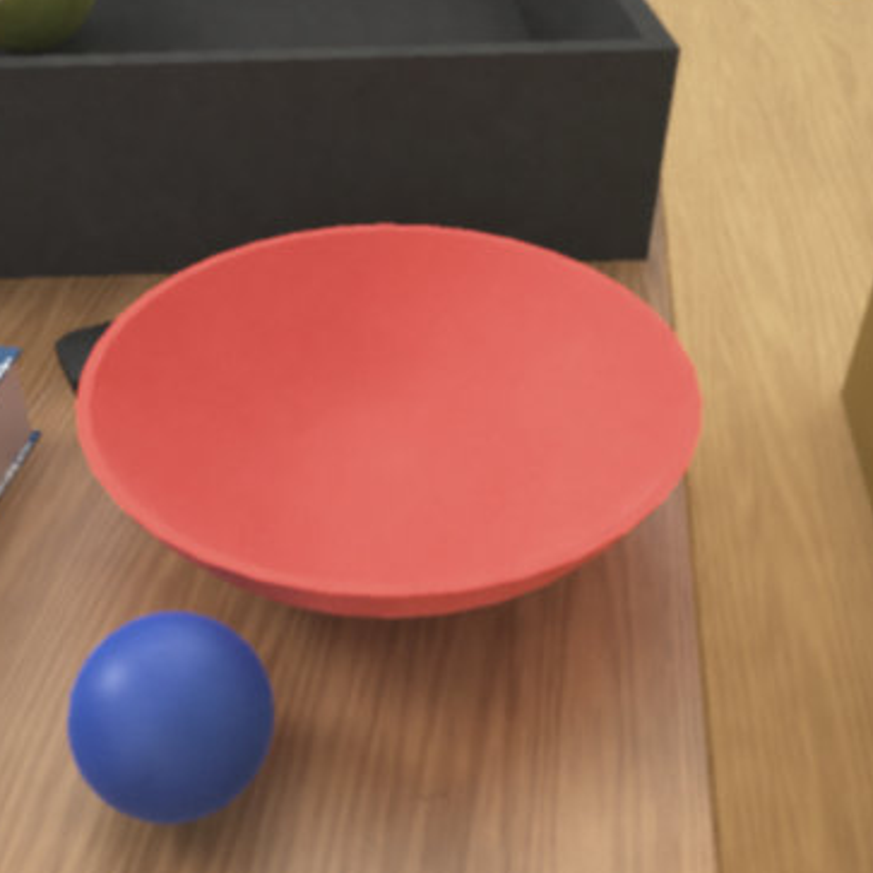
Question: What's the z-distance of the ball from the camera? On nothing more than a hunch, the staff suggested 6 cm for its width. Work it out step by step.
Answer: True size ≈ 3.8 cm
Opposite edges: (68, 717), (272, 717)
Apparent size = 272 - 68 = 204 px
Focal length ≈ 1130 px
Depth = focal length · true size / apparent size = 1130 · 3.8 / 204 = 21.0 cm
